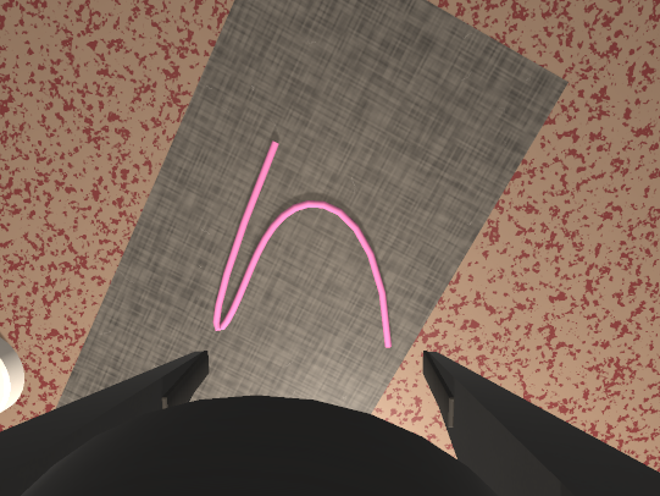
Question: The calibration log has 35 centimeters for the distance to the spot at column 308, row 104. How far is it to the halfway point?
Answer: 17.5 centimeters

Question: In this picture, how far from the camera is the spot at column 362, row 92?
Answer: around 34.7 centimeters

